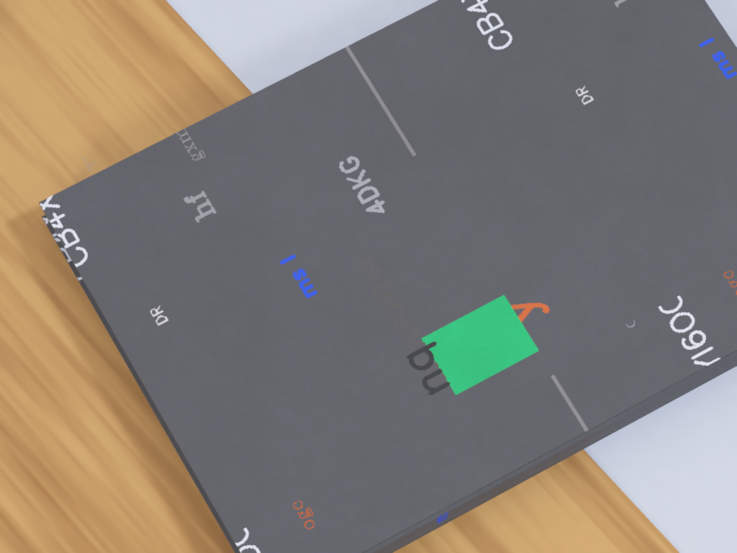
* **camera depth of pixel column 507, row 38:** 841 millimeters.
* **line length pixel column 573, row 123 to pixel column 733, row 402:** 81 millimeters.
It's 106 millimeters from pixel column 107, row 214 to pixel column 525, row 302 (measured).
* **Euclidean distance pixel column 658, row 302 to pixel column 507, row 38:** 81 millimeters.
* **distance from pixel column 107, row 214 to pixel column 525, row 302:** 106 millimeters.
